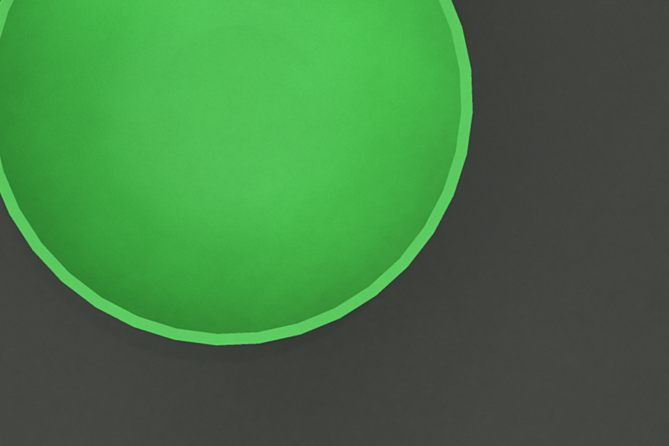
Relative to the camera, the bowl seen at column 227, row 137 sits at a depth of 0.337 m.
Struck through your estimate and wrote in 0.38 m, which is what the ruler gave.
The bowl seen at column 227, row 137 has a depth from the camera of 0.38 m.
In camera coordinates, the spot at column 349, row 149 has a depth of 0.379 m.
